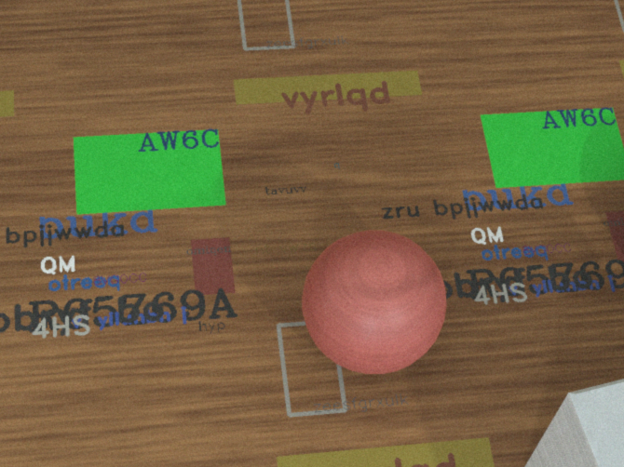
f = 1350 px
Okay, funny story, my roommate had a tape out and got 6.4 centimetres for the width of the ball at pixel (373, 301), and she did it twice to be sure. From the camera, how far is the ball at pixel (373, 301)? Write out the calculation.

True size = 6.4 cm (your figure)
Edge pixels: (323, 251), (425, 352)
Apparent size = sqrt((425 - 323)^2 + (352 - 251)^2) = 144 px
Depth = focal length * true size / apparent size = 1350 * 6.4 / 144 = 60.0 cm
